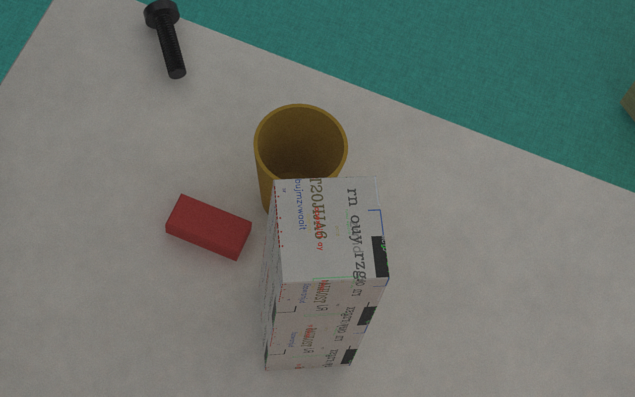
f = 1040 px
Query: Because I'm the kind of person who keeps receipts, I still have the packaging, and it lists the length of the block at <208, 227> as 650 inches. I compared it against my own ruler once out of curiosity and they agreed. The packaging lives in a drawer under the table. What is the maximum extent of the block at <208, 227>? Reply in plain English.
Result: Roughly 2.5 inches. The 650 inches figure must have the wrong number or unit.
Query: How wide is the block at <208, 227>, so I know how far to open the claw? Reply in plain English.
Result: Just about 1.3 inches.
